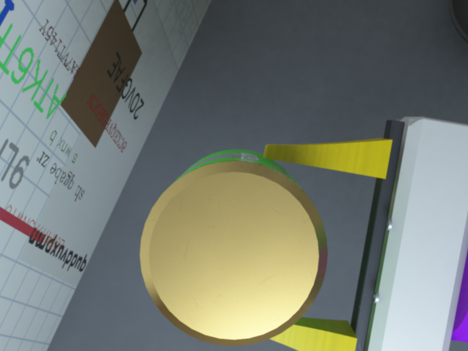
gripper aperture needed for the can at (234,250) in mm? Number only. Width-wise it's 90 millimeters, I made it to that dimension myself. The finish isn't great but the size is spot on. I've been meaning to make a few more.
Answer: 90
